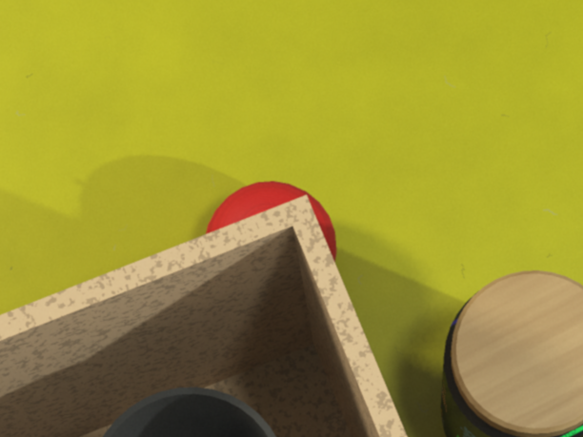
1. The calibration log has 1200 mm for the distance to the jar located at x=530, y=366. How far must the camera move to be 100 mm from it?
1100 mm
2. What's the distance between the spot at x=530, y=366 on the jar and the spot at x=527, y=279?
about 46 mm
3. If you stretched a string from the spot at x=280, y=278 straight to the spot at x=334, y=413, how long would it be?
about 176 mm
